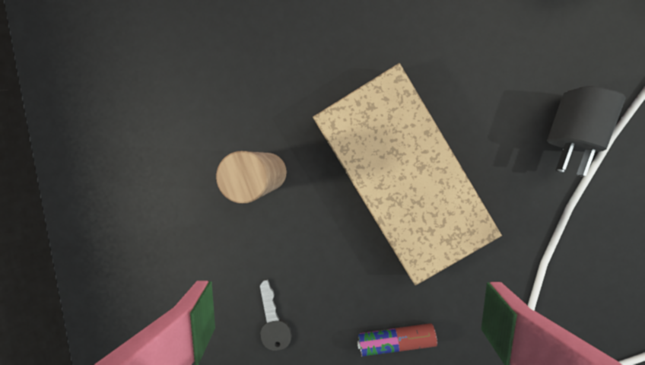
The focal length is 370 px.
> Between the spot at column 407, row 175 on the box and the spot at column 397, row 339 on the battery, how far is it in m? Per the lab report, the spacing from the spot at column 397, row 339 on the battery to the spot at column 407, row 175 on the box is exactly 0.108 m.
0.108 m
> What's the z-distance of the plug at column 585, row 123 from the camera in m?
0.209 m
